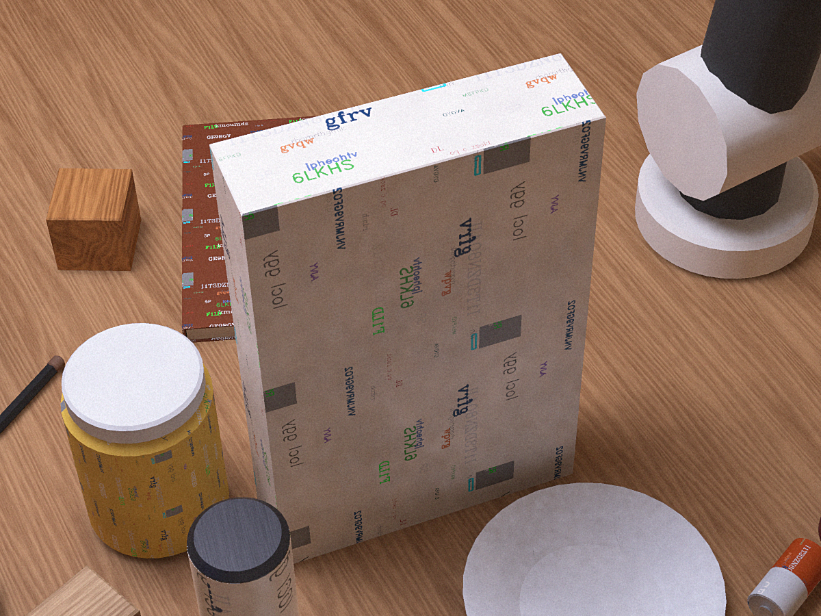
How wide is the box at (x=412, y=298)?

199 mm

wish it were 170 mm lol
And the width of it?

199 mm

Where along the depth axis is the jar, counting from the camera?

931 mm

